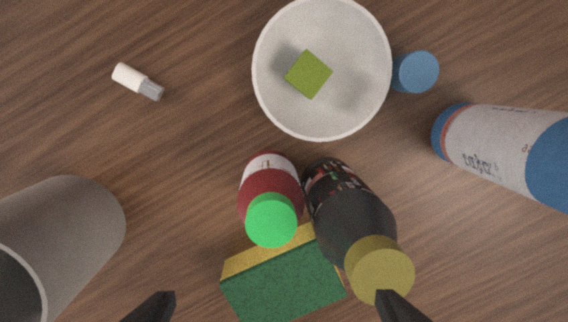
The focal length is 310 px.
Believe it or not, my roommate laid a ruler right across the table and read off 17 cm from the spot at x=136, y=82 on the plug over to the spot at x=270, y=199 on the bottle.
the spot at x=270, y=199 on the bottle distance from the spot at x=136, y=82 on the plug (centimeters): 17
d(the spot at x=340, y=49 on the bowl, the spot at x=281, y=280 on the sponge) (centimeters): 22
